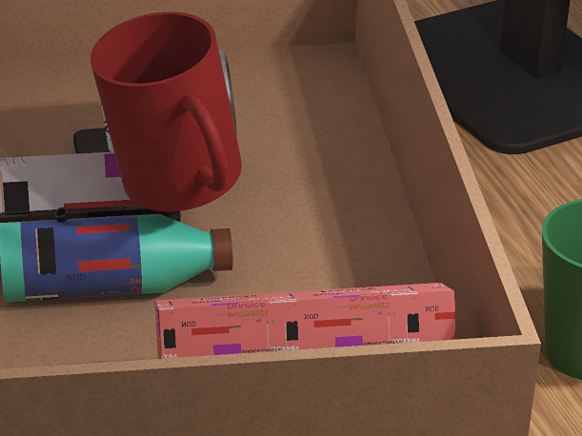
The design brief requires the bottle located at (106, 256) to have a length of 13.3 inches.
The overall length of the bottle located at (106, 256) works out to 6.3 inches.
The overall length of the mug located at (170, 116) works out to 5.2 inches.
